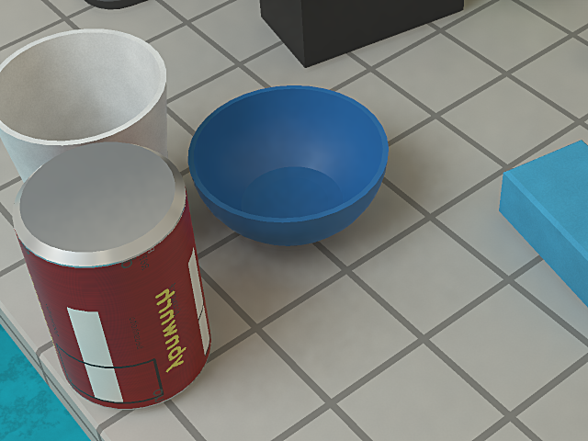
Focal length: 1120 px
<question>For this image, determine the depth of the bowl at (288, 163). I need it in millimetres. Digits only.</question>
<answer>634</answer>
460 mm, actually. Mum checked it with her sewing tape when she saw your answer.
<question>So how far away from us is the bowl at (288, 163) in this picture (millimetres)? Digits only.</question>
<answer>460</answer>
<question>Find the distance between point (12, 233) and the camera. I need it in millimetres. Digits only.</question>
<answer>447</answer>
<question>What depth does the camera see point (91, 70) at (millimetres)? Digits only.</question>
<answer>419</answer>
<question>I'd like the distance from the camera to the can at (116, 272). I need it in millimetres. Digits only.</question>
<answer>332</answer>
